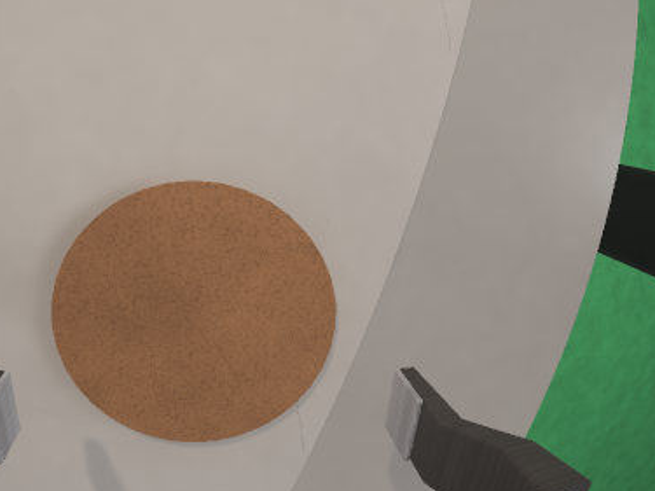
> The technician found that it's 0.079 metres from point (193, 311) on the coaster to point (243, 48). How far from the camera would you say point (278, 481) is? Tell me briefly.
The depth at point (278, 481) is 0.176 metres.
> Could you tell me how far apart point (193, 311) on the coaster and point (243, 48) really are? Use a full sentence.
A straight line from point (193, 311) on the coaster to point (243, 48) would be 0.079 metres long.
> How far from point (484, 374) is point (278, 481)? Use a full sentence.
A straight line from point (278, 481) to point (484, 374) would be 0.089 metres long.
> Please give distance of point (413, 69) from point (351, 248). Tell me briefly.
Between point (413, 69) and point (351, 248), the distance is 0.059 metres.
